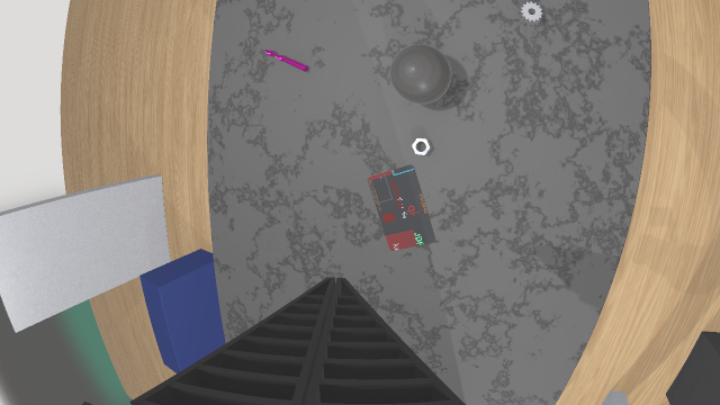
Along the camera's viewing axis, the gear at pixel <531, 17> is 24cm out.
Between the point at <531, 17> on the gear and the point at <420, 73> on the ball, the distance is 12.6cm.
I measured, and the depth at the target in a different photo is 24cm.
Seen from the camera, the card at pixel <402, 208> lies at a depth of 34.7cm.
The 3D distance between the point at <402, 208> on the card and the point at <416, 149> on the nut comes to 6.6cm.
